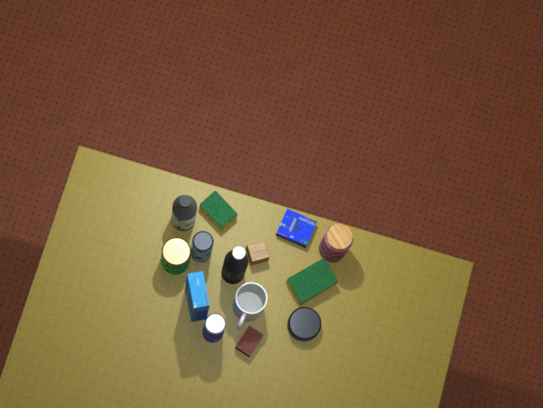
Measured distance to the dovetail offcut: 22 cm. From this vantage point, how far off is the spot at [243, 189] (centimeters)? 421
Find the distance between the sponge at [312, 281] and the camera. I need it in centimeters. 344
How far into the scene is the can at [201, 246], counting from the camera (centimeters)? 334
